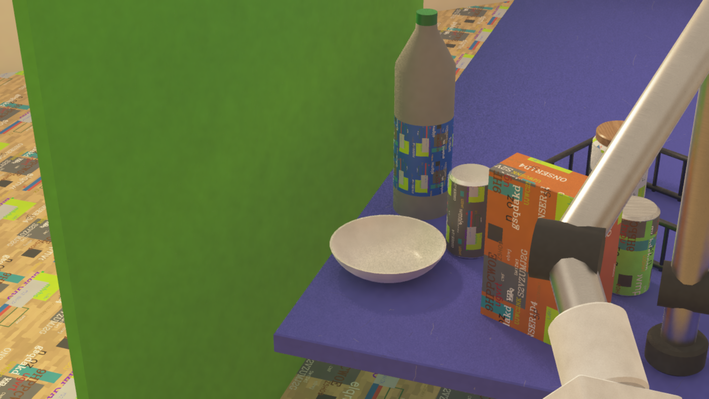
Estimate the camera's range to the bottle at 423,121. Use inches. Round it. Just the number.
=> 60
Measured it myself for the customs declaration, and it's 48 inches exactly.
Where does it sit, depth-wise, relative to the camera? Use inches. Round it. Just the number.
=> 48
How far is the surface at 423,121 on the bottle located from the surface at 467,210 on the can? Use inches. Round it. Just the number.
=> 5
